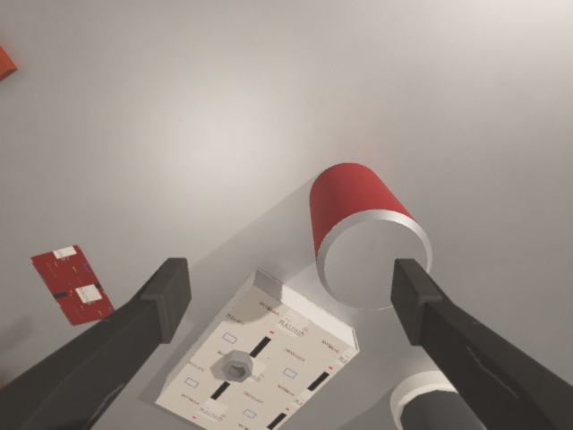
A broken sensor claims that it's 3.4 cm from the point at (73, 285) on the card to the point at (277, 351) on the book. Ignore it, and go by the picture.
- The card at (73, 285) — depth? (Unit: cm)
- It's roughly 34.8 cm from the lens.
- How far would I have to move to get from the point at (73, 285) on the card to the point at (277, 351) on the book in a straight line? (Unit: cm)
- I get 21.5 cm.
